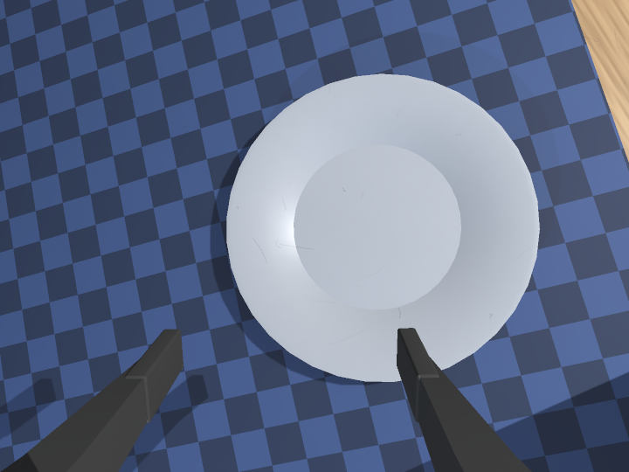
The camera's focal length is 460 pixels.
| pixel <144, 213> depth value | 11.3 inches |
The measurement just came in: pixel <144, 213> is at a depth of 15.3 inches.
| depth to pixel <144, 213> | 15.3 inches |
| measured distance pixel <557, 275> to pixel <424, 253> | 3.7 inches |
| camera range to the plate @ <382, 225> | 13.6 inches |
